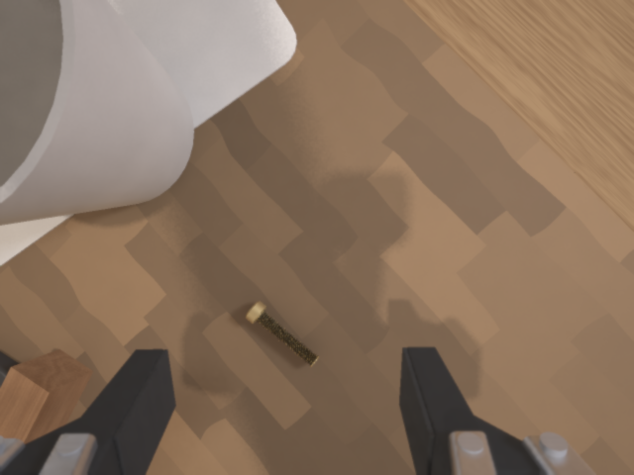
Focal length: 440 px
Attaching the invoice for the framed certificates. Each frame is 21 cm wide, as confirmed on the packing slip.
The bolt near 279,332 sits 18 cm from the camera.
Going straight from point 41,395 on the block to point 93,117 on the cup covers 13 cm.
